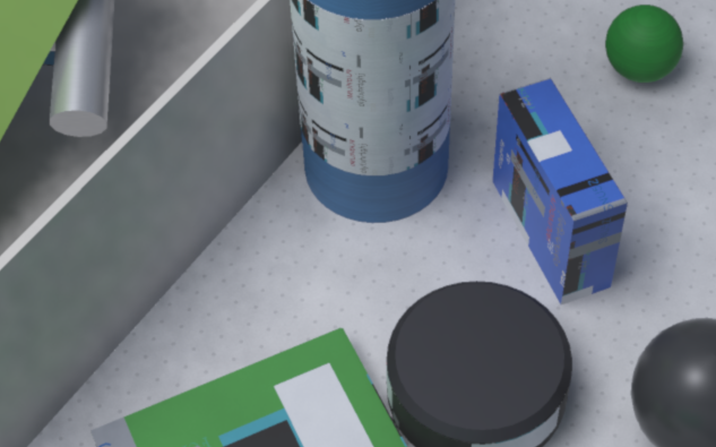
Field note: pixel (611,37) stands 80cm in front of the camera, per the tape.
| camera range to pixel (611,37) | 80cm |
